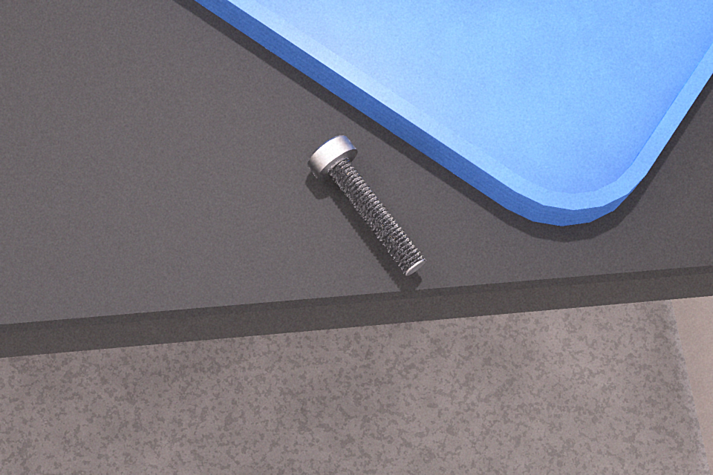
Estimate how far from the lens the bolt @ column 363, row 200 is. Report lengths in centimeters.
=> 36.1
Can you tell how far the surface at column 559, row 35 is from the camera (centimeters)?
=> 39.9
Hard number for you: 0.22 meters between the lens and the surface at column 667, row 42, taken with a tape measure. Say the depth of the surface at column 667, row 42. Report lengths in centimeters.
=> 22
